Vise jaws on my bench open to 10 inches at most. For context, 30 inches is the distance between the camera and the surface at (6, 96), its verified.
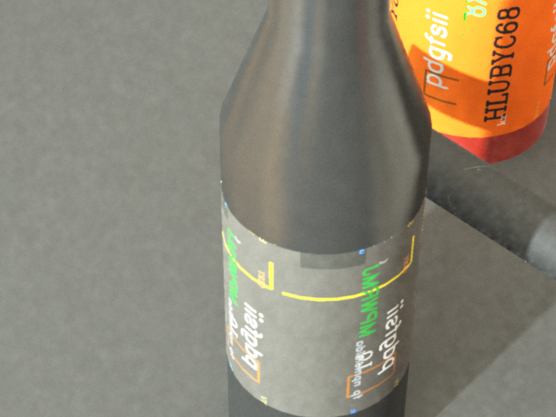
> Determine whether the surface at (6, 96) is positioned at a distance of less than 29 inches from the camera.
No.
